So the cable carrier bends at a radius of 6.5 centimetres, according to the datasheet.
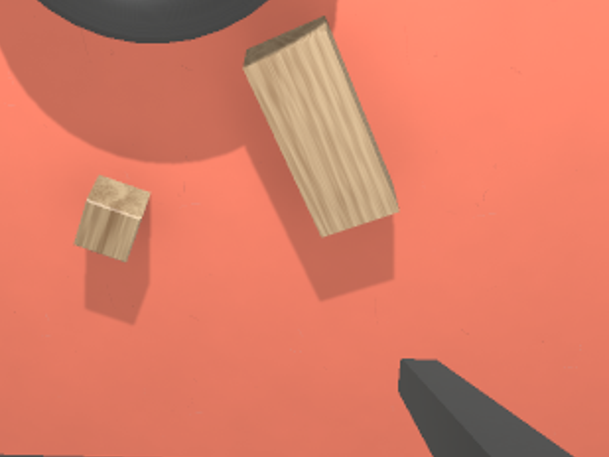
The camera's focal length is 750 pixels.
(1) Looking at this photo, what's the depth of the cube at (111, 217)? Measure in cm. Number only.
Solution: 43.5
